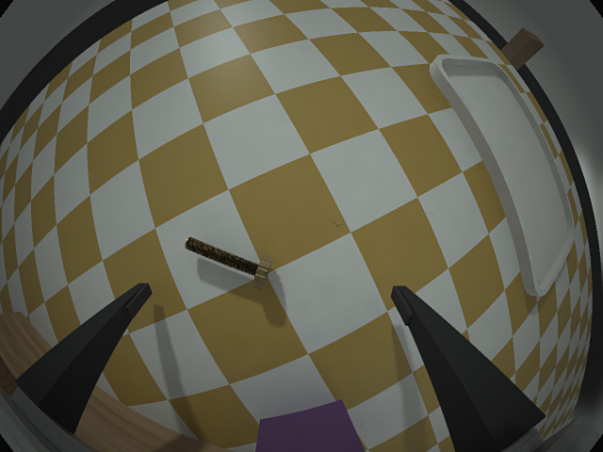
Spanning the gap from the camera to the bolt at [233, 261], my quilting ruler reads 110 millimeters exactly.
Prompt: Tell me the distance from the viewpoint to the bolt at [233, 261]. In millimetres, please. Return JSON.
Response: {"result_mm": 110}

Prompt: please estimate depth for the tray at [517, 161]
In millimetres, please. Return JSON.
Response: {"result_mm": 147}

